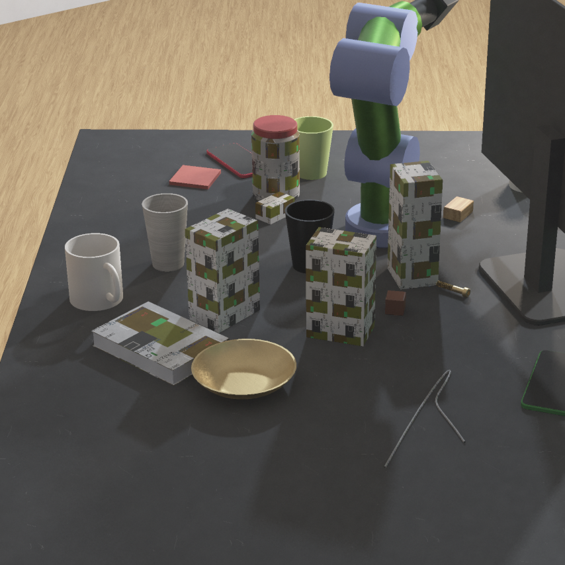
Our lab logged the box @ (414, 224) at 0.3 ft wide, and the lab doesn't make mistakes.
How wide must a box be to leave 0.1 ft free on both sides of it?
Going by the figure you gave, it's 0.5 ft.

